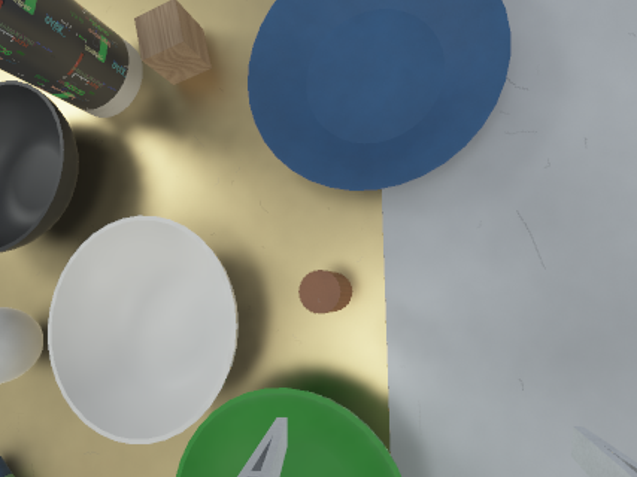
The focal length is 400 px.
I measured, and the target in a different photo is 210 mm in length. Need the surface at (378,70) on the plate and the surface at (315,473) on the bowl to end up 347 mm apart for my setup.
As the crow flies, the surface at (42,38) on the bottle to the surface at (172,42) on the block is 75 mm.
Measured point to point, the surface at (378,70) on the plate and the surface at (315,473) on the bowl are 261 mm apart.
